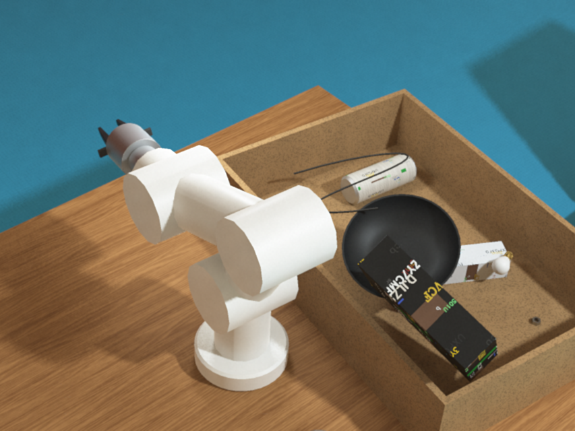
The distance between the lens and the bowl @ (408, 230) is 1.68 m.
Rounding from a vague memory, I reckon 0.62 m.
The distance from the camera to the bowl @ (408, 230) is 1.68 m.
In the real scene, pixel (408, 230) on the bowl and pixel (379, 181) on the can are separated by 0.19 m, point to point.
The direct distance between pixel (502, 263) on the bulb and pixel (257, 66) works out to 1.72 m.
